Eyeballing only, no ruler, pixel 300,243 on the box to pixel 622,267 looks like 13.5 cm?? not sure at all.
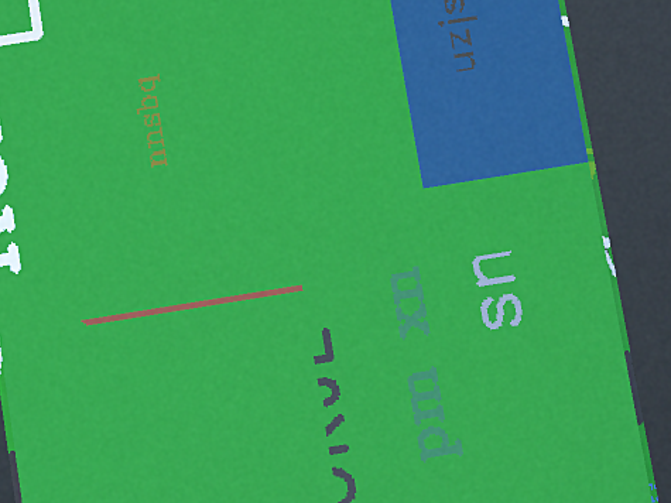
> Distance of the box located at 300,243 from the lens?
Roughly 15.5 cm
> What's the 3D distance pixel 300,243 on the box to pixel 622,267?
Roughly 17.4 cm
